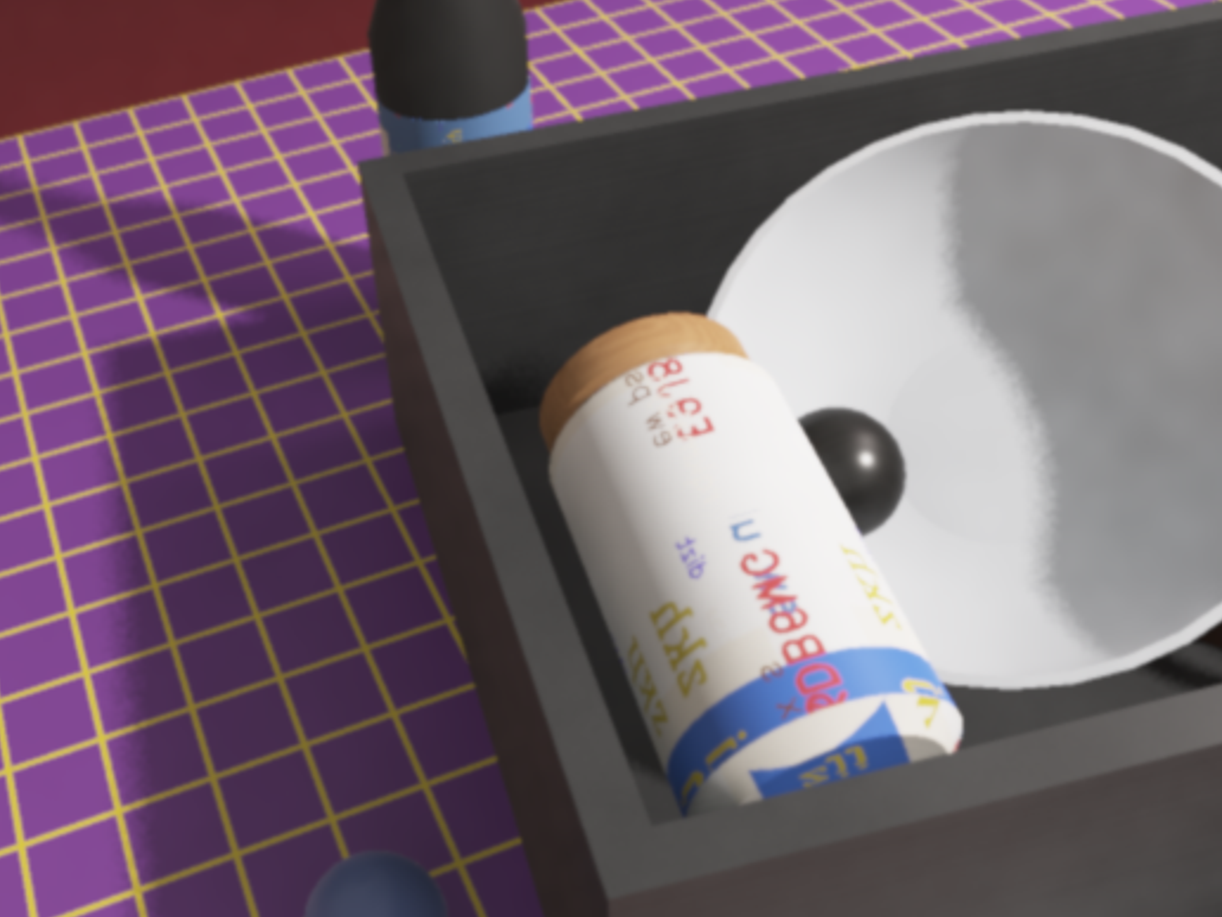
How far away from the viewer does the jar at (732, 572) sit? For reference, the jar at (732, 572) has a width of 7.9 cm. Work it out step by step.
Physical size ≈ 7.9 cm (given)
Edges: (601, 611), (846, 515)
Apparent size = √((846 - 601)² + (611 - 515)²) = 263 px
Focal length ≈ 1490 px
Distance = focal length · physical size / apparent size = 1490 · 7.9 / 263 = 44.8 cm
